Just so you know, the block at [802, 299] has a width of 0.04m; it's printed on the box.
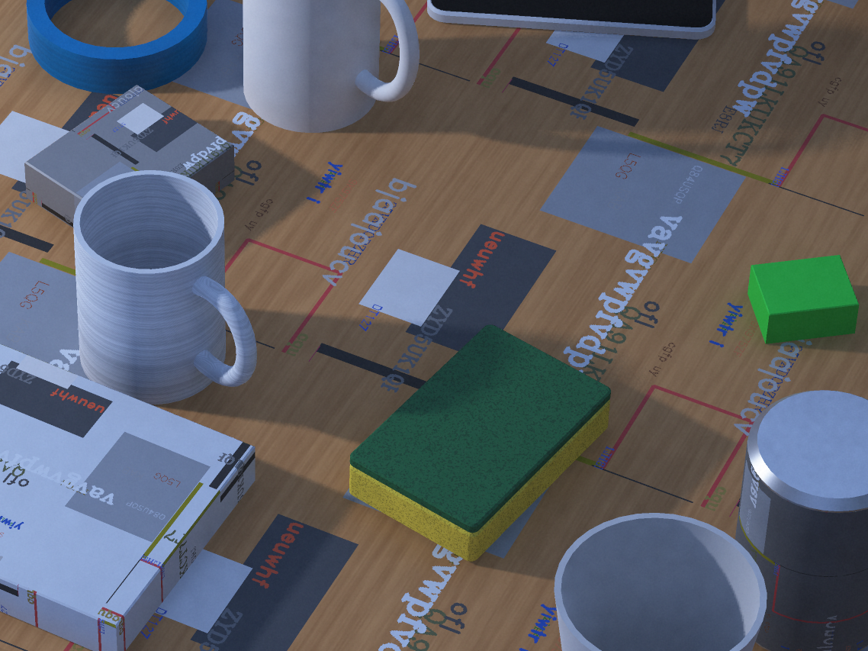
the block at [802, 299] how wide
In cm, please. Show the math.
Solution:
Physical span ≈ 4.0 cm (from the question)
So the width is 4.0 cm.
